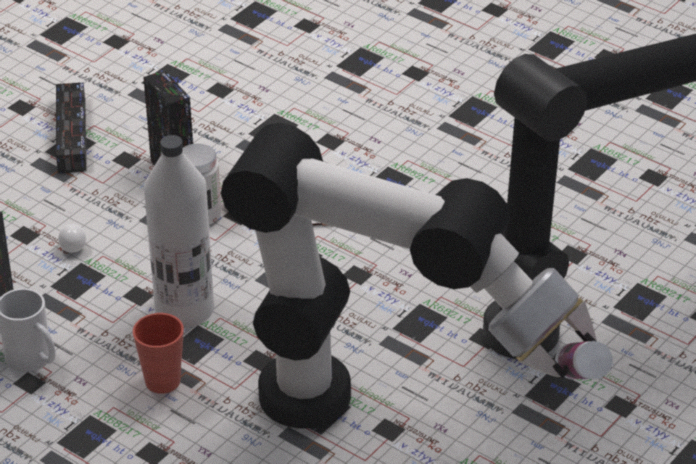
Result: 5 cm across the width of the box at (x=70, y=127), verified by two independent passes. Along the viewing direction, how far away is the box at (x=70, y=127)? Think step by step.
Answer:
Actual size ≈ 5.0 cm (given)
Opposite edges: (56, 127), (86, 127)
Size in pixels = 86 - 56 = 30 px
Focal length ≈ 2220 px
Depth = focal length * actual size / size in pixels = 2220 * 5.0 / 30 = 370.0 cm
